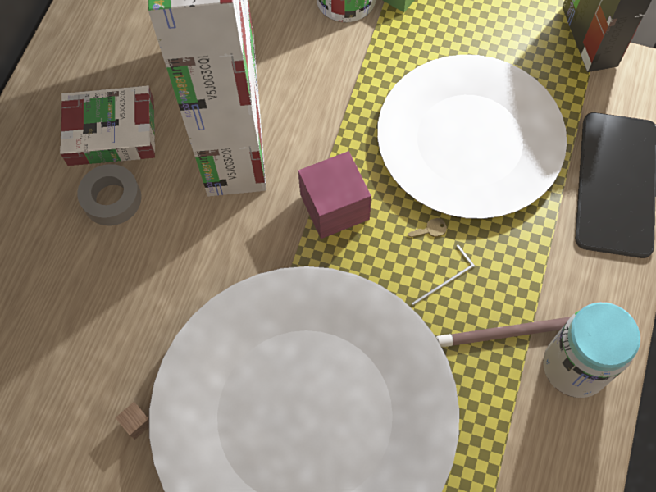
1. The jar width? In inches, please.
2.3 inches.
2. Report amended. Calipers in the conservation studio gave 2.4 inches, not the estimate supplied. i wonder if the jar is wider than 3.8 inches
Nope.
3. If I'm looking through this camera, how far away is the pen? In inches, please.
32.2 inches.
